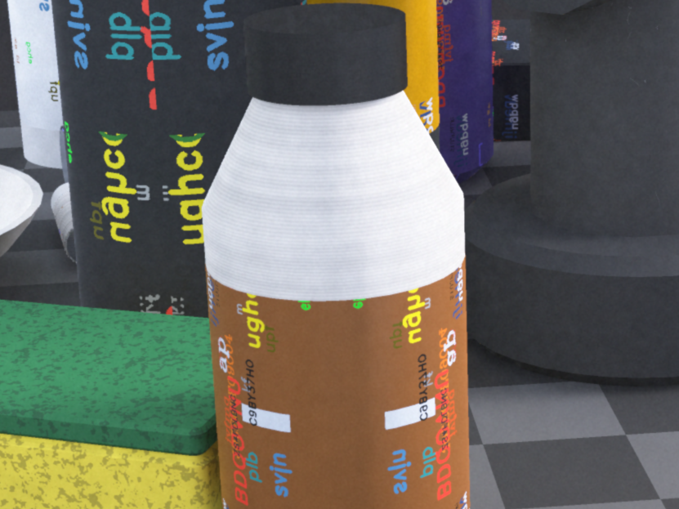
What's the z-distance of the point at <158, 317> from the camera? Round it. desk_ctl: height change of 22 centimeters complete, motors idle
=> 41 centimeters
